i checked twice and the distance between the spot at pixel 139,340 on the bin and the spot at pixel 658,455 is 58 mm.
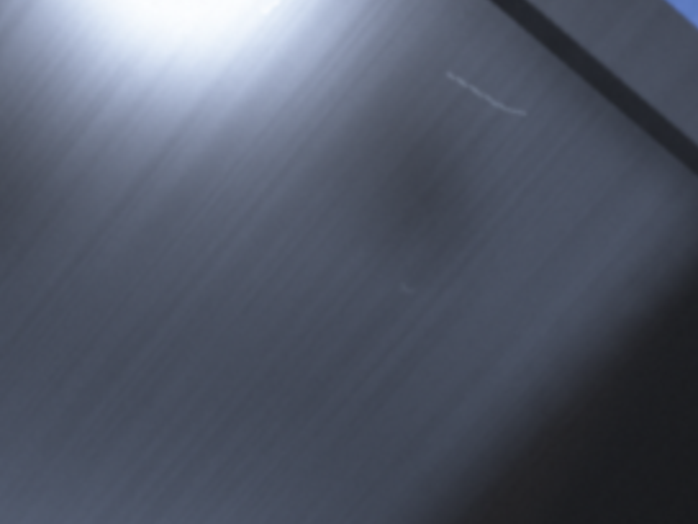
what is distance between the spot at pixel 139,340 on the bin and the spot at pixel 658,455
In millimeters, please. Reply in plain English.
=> It's 58 mm.
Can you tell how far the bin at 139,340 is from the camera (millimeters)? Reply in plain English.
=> It's 172 mm away.
